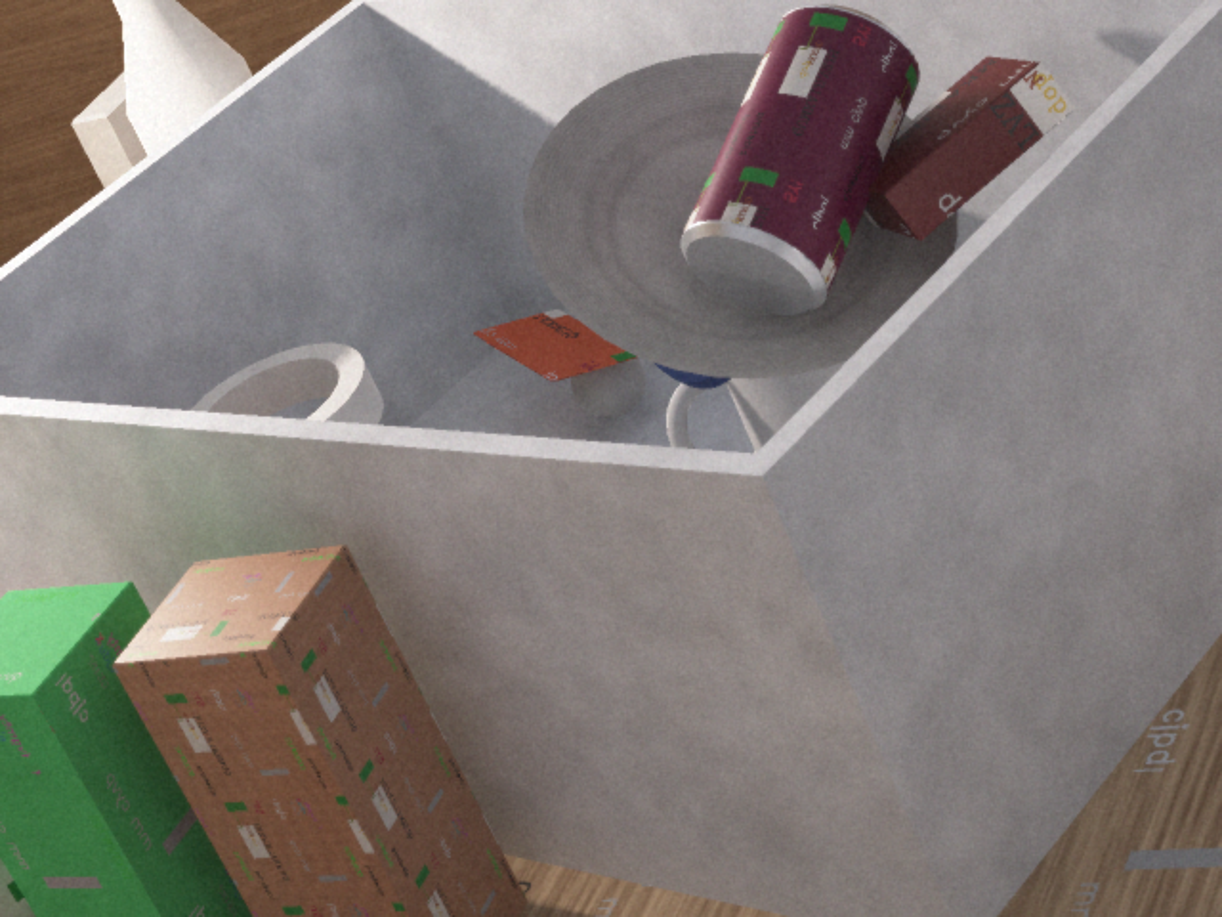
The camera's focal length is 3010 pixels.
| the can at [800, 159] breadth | 0.06 metres |
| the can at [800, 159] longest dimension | 0.13 metres |
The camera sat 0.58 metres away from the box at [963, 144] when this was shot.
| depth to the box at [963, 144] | 0.58 metres |
